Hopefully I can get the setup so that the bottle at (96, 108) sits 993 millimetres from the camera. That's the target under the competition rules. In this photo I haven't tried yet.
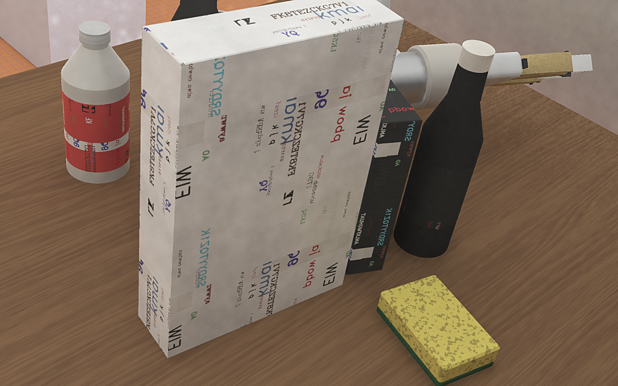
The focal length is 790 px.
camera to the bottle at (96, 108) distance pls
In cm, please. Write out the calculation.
Real size: about 17.3 cm
Edge pixels: (95, 20), (95, 183)
Apparent size = 183 - 20 = 163 px
Depth = focal length * real size / apparent size = 790 * 17.3 / 163 = 83.8 cm
